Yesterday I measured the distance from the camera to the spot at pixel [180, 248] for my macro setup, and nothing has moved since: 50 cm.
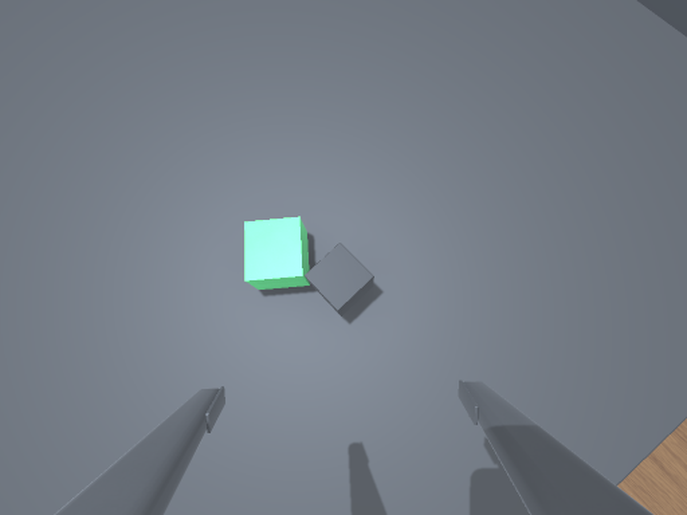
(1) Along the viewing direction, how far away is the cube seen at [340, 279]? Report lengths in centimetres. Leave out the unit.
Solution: 42.3
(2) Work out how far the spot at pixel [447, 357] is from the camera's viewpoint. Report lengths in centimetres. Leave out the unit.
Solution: 44.6
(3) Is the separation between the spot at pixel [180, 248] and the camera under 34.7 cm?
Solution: Nope.
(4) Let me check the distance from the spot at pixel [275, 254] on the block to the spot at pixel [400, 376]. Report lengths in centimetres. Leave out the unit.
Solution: 19.1
